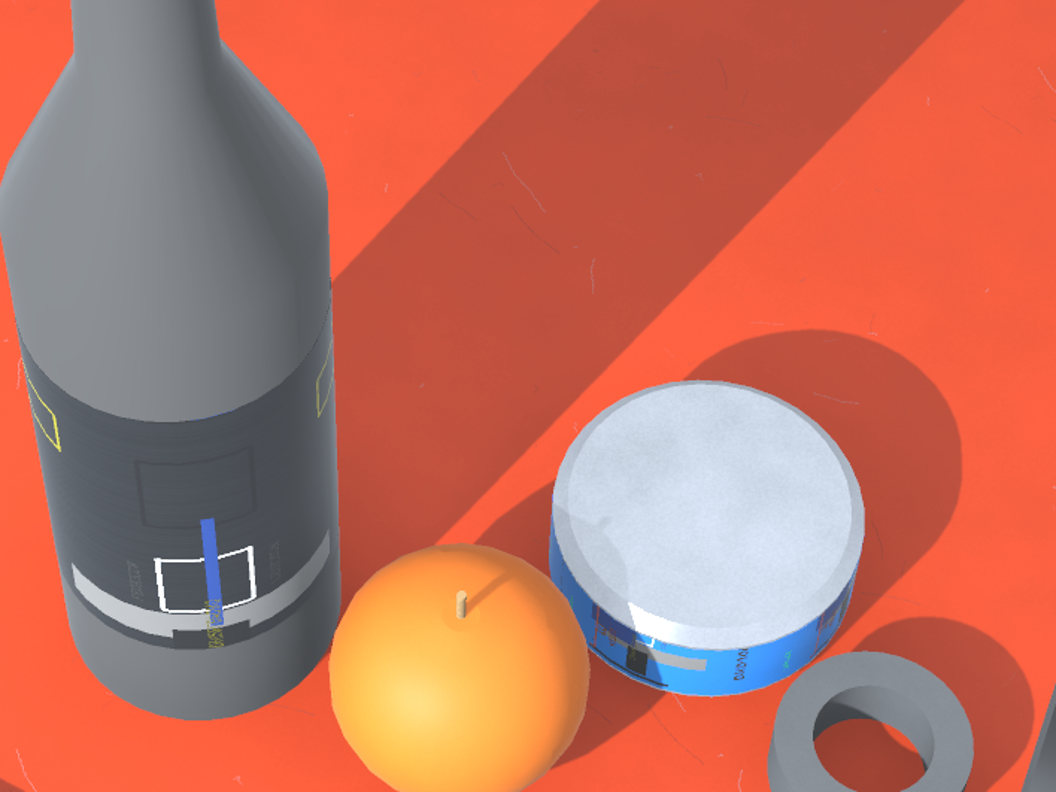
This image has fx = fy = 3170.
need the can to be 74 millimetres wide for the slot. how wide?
83 millimetres.

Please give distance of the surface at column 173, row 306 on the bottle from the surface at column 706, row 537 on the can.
209 millimetres.

